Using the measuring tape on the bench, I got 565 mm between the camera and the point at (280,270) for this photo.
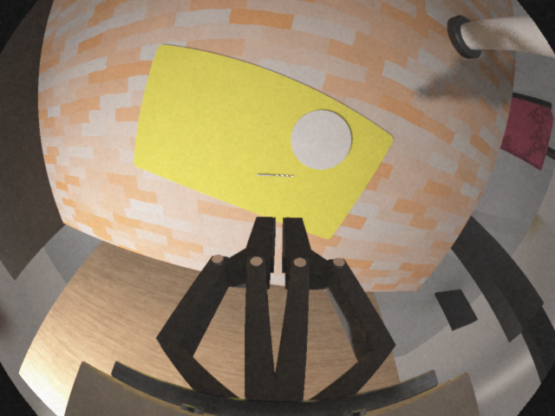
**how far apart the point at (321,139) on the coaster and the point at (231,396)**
388 mm

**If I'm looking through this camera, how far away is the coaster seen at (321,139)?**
363 mm

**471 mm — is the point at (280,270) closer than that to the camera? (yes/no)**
No

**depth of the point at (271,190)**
428 mm

